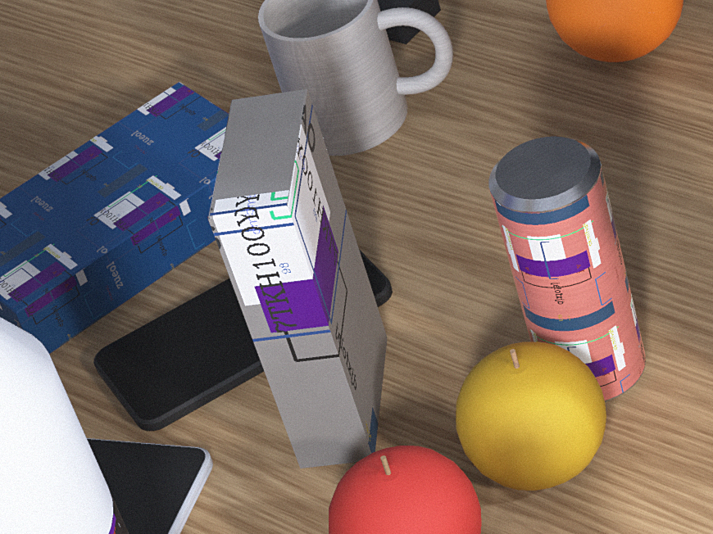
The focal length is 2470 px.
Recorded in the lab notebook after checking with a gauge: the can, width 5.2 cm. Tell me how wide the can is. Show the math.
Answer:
Real size ~ 5.2 cm (your figure)
No estimate is needed, so the answer is 5.2 cm.
